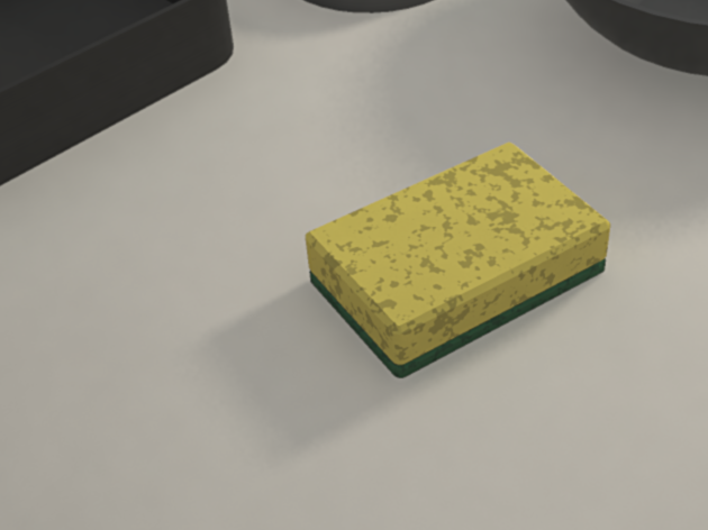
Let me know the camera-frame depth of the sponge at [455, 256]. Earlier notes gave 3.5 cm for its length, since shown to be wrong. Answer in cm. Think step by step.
Real span: about 9.4 cm
Opposite edges: (339, 313), (570, 191)
Apparent span = sqrt((570 - 339)^2 + (313 - 191)^2) = 261 px
Focal length: about 1130 px
Depth = focal length * real span / apparent span = 1130 * 9.4 / 261 = 40.7 cm
